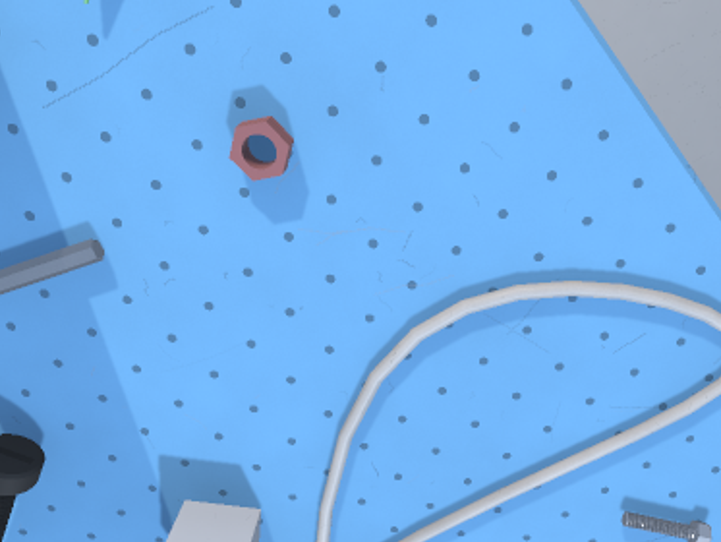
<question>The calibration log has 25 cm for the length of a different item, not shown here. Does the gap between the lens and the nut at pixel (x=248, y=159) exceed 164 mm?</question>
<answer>Yes</answer>
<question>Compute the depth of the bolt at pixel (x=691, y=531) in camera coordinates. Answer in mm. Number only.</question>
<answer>269</answer>
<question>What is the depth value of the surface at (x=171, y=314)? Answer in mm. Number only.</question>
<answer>259</answer>
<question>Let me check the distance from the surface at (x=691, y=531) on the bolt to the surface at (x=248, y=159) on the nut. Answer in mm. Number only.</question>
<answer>217</answer>
